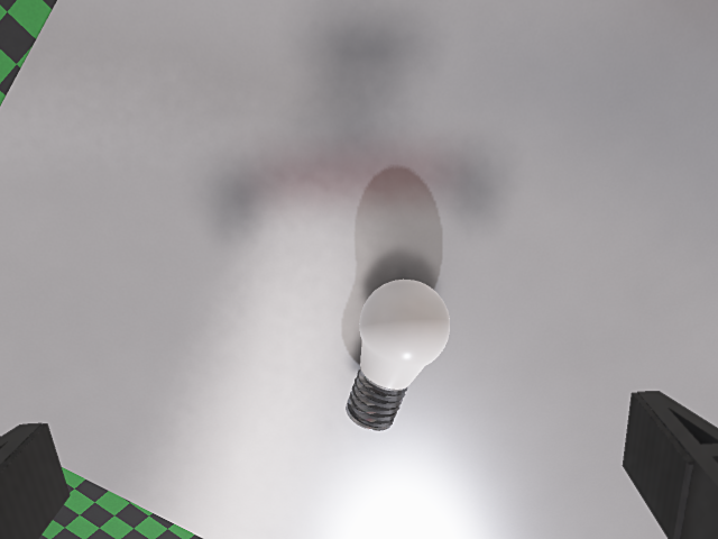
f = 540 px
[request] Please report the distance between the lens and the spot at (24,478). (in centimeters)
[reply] 10
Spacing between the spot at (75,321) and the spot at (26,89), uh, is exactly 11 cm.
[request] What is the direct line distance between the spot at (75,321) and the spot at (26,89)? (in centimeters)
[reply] 11
